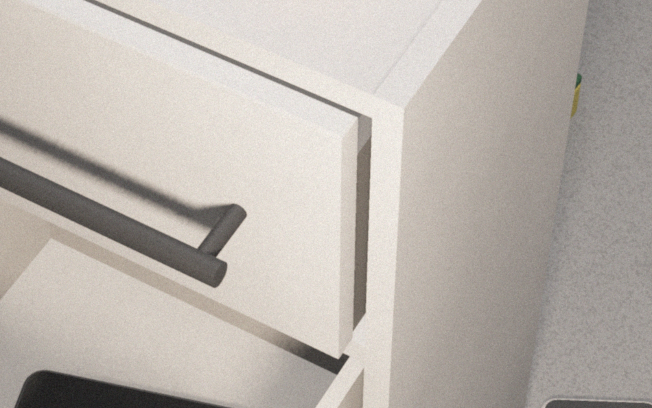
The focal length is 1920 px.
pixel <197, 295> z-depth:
98.6 cm
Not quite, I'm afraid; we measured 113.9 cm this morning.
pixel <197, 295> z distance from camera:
113.9 cm
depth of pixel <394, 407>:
96 cm
